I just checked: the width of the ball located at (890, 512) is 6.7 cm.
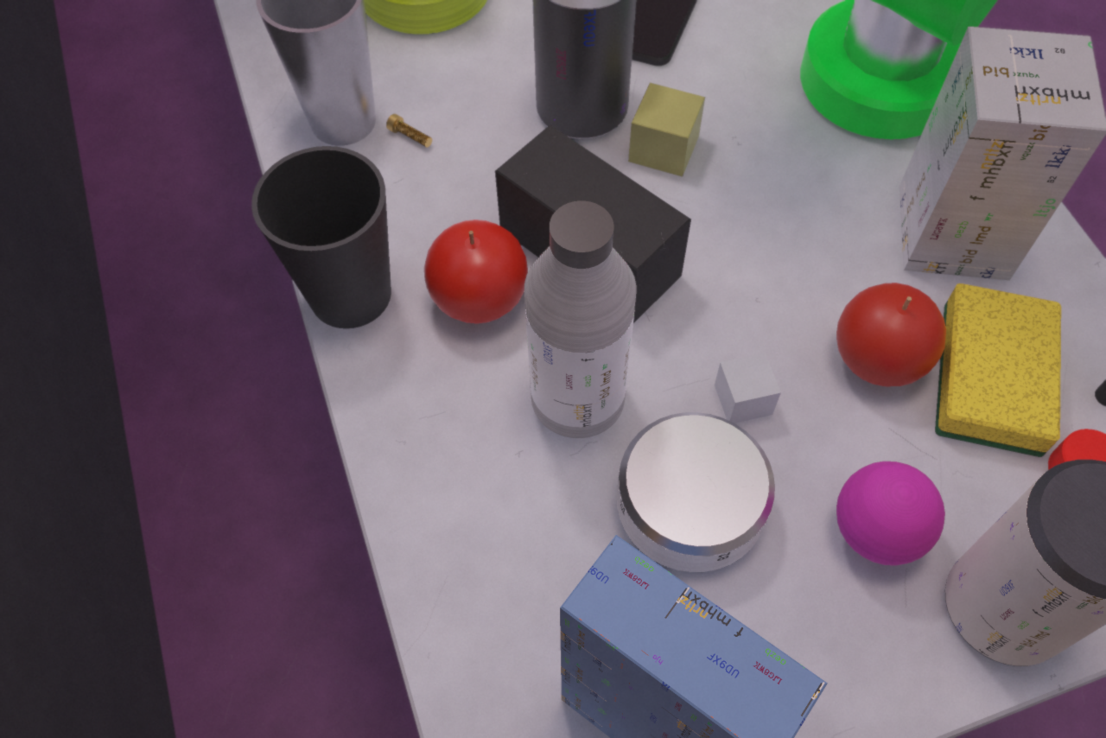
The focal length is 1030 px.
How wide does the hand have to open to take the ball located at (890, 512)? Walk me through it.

True span ≈ 6.7 cm, as given
Answer: 6.7 cm
